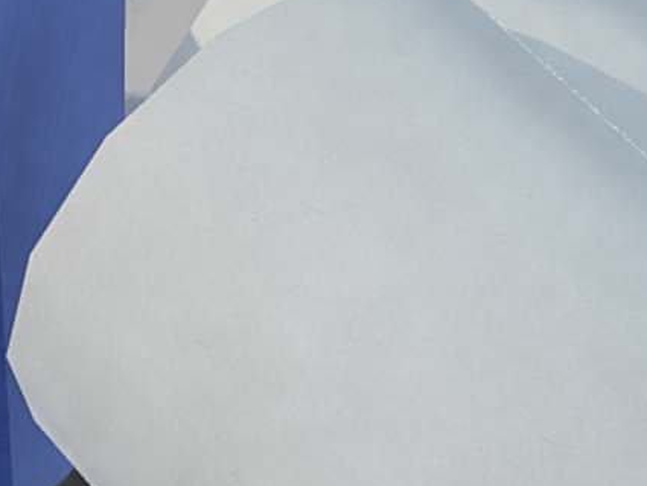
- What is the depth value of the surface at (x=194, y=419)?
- 36.7cm
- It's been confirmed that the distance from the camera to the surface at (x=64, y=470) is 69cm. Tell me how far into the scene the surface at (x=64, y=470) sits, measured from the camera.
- 69cm
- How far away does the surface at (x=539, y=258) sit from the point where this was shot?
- 35.1cm
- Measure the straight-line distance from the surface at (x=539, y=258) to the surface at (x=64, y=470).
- 36cm
